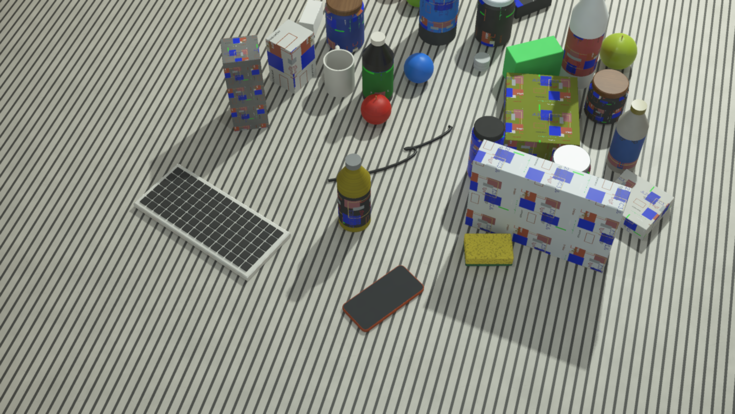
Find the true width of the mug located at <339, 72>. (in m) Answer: 0.06 metres.
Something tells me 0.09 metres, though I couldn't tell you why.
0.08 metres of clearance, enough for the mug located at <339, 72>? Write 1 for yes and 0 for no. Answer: 1
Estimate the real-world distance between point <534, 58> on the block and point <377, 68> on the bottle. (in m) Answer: 0.35 metres.
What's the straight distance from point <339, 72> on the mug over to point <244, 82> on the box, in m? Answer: 0.22 metres.
